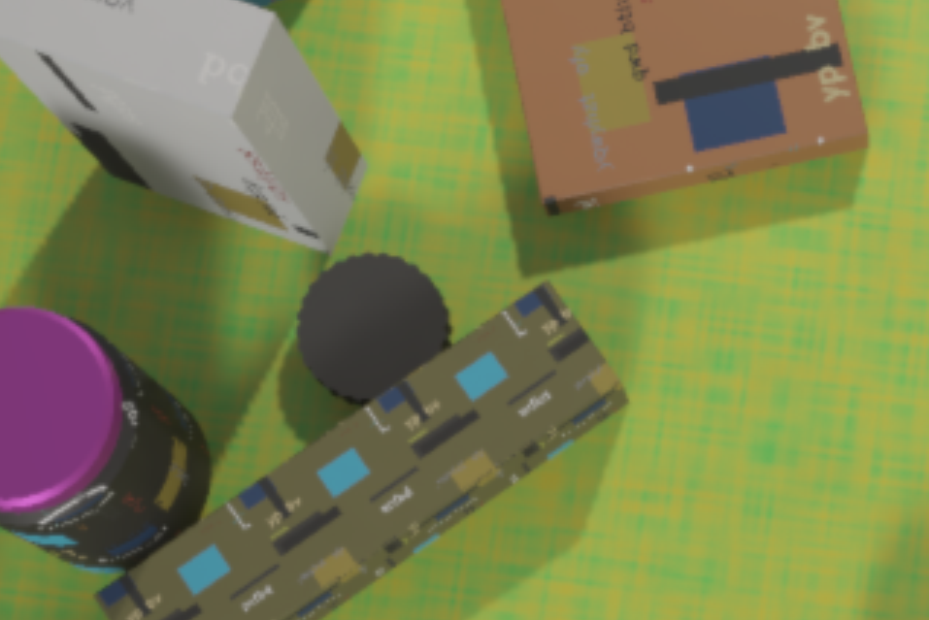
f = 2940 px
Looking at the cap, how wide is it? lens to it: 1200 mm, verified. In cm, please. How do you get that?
Distance from the camera: about 120.0 cm (your figure)
Endpoints: (306, 364), (430, 278)
Size in the image = sqrt((430 - 306)^2 + (364 - 278)^2) = 151 px
Actual size = distance from the camera * size in the image / focal length = 120.0 * 151 / 2940 = 6.2 cm
